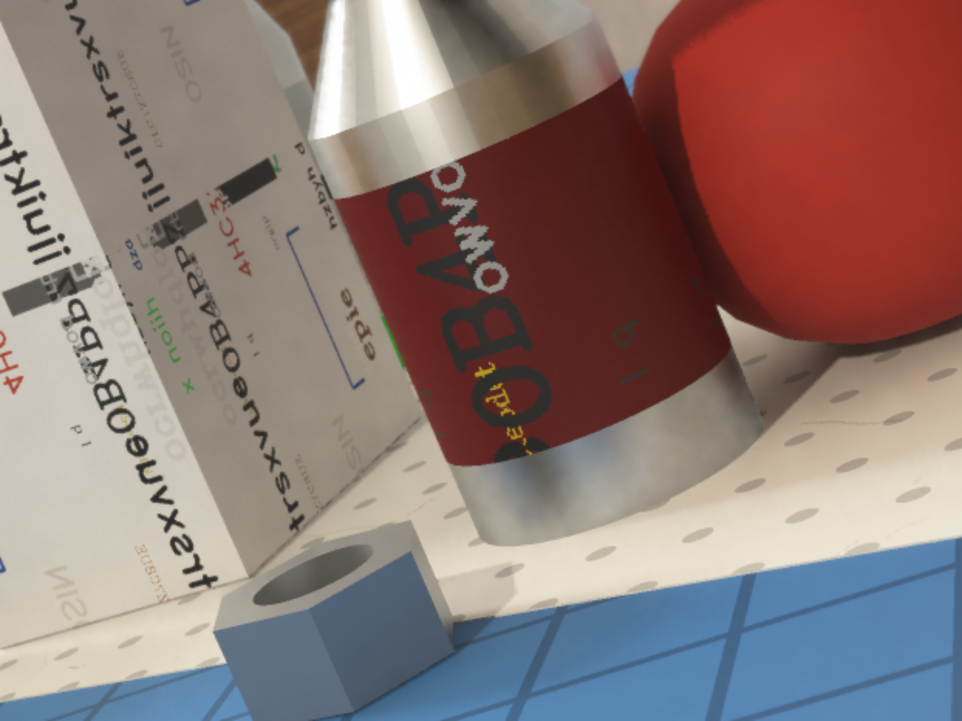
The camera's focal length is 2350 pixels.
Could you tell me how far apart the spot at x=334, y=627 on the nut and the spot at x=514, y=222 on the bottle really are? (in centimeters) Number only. 7.4
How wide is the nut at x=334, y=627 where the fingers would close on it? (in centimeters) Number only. 3.3
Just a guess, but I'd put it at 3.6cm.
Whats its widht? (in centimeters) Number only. 3.3
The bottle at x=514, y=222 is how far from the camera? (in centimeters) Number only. 37.3
